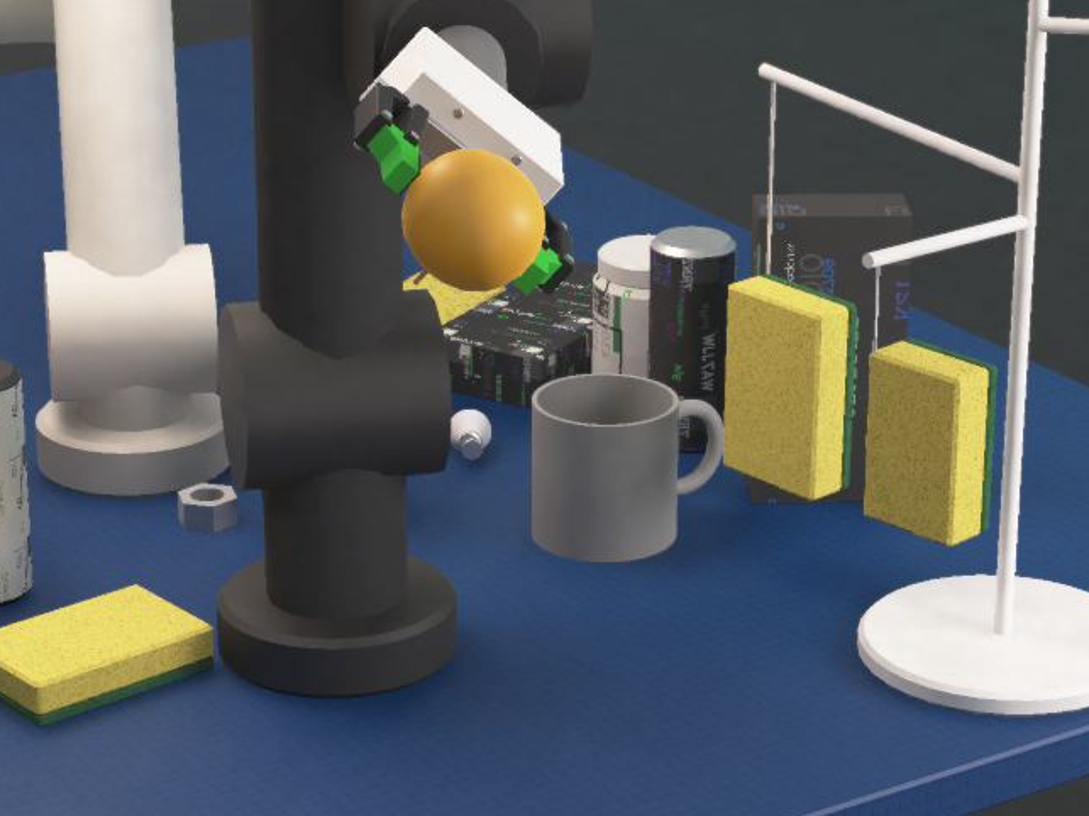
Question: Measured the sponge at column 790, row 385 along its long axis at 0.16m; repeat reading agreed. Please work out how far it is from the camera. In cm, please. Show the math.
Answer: True size = 16.0 cm (given)
Endpoints: (784, 488), (793, 284)
Size in the image = √((793 − 784)² + (488 − 284)²) = 204 px
Focal length ≈ 3470 px
Depth = focal length × true size / size in the image = 3470 × 16.0 / 204 = 272.2 cm
